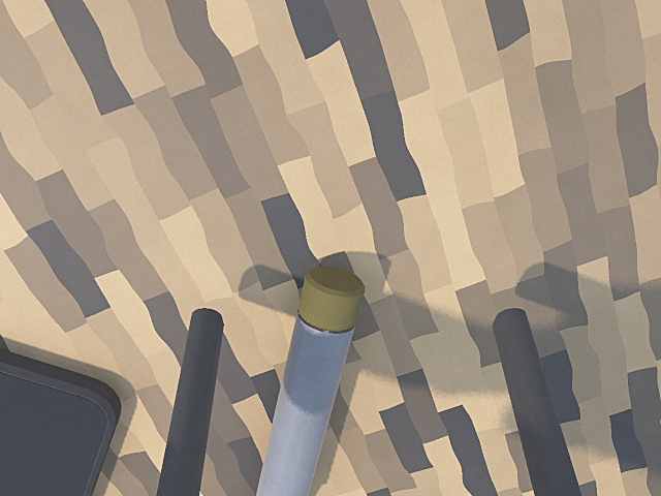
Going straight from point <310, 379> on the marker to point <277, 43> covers 3.3 inches.
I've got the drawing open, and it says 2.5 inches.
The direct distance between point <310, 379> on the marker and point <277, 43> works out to 2.5 inches.
